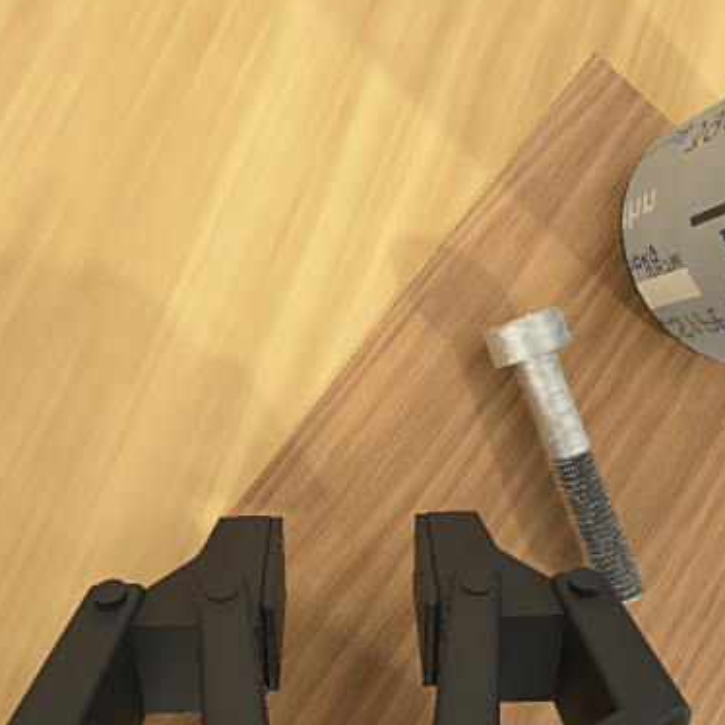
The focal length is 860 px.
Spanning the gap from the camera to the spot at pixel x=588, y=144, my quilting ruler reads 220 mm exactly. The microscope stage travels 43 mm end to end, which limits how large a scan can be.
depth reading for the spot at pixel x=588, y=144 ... 220 mm
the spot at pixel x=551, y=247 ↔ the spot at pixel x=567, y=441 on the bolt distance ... 50 mm
